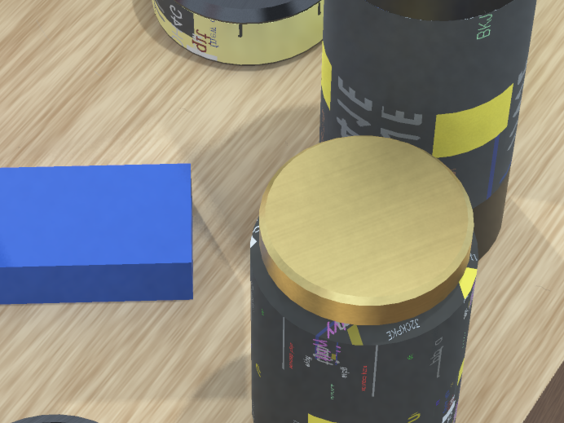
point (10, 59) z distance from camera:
855 mm
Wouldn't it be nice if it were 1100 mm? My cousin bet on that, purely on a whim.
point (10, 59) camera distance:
855 mm
